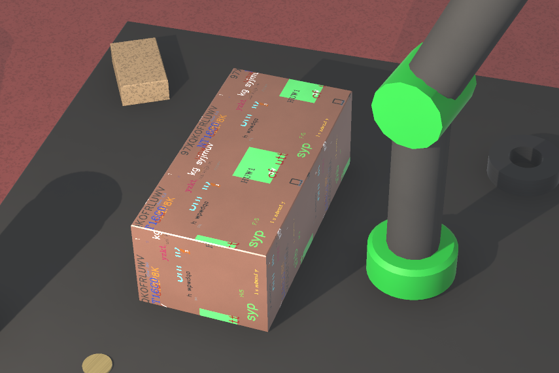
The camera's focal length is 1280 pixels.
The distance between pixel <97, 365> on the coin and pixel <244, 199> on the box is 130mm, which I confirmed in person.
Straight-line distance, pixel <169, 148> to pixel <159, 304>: 155mm.
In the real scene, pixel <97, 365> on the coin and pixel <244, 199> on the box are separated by 130mm, point to point.
